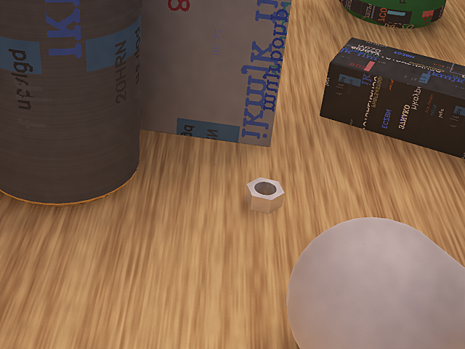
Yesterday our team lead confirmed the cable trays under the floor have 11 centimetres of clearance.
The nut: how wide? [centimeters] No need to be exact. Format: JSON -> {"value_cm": 2}
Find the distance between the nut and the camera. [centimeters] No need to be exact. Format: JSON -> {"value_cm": 30}
